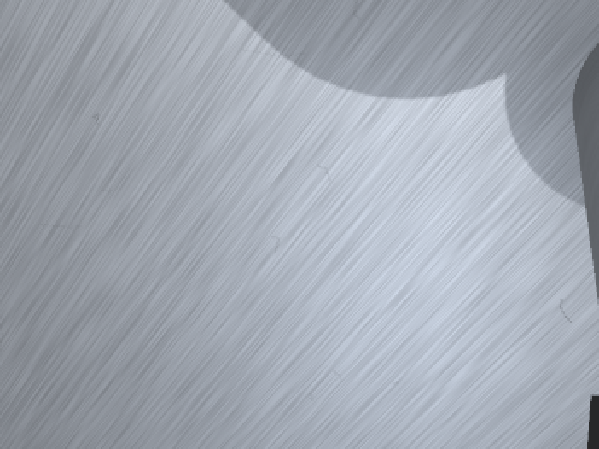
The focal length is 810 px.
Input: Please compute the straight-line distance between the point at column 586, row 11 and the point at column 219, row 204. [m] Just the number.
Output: 0.107
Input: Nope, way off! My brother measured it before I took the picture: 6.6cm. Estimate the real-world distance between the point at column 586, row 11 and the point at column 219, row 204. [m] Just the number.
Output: 0.066
